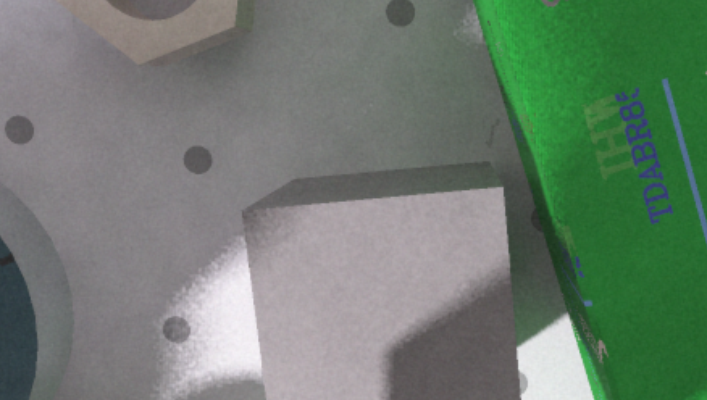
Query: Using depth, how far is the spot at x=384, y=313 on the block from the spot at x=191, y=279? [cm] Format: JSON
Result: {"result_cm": 5.4}
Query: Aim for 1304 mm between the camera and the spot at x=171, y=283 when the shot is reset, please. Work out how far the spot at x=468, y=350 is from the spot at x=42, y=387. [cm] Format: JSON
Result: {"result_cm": 7.4}
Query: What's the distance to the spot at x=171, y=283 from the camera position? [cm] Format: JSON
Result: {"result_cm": 16.9}
